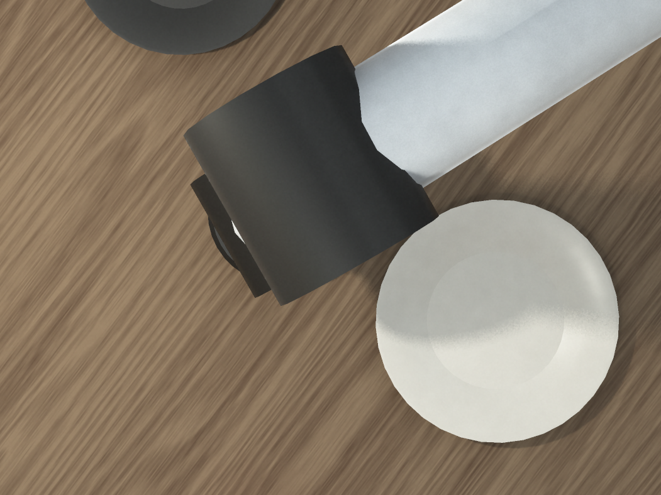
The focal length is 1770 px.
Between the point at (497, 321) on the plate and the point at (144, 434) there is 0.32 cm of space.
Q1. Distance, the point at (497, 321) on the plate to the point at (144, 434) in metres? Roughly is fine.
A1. I think there's been a mix-up: it looks like 0.32 m, not 0.32 cm.

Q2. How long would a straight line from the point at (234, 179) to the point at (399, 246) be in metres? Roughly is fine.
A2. 0.67 m.

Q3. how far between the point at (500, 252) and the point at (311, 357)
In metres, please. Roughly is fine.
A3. 0.19 m.

